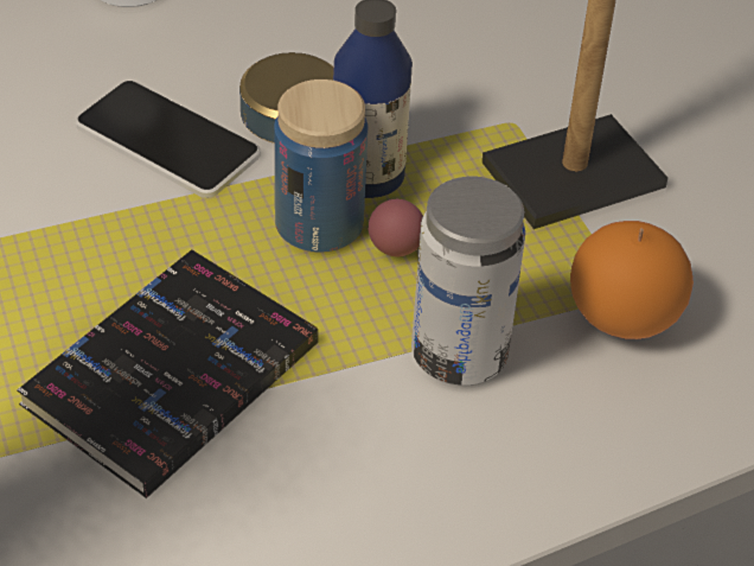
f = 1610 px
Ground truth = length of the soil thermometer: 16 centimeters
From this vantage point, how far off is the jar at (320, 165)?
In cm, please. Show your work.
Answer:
True size ≈ 12.9 cm
Edges: (320, 80), (320, 250)
Size in the image = 250 − 80 = 170 px
Distance = focal length × true size / size in the image = 1610 × 12.9 / 170 = 122.2 cm
